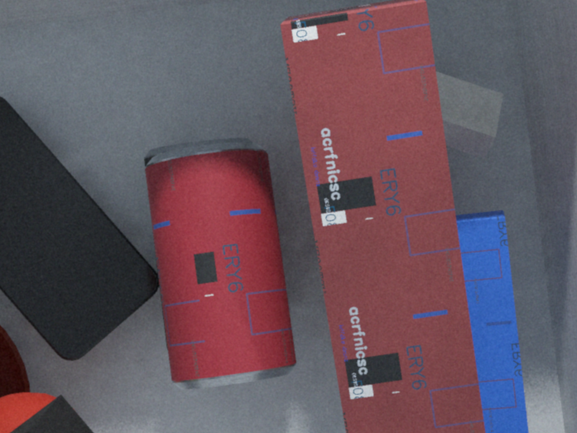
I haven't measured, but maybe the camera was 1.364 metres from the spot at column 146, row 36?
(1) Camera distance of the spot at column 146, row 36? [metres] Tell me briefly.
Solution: 0.729 metres.
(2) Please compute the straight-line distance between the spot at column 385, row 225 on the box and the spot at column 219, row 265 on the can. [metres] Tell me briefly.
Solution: About 0.093 metres.
